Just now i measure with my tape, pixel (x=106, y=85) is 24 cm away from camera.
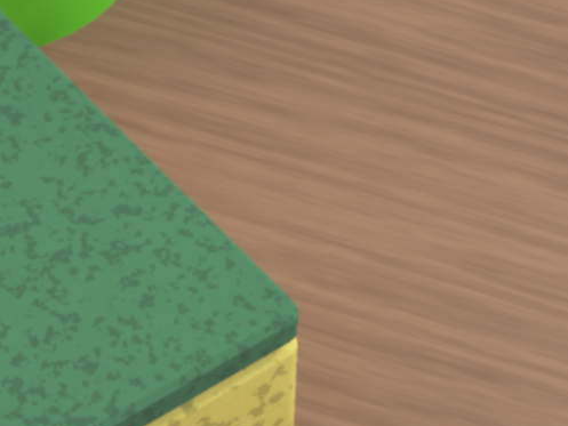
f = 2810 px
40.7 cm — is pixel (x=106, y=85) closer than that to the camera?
yes
